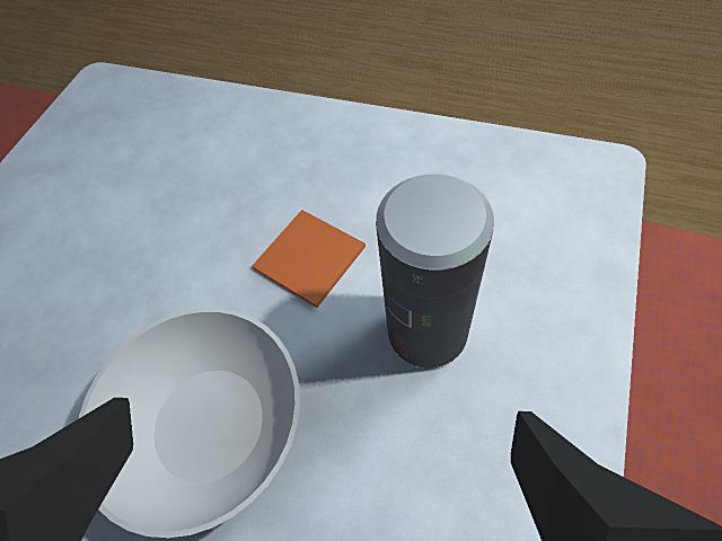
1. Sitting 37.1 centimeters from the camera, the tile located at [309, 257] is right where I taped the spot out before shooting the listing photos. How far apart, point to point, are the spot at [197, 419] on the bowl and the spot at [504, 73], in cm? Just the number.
179.2
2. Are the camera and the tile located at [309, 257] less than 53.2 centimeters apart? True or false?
true
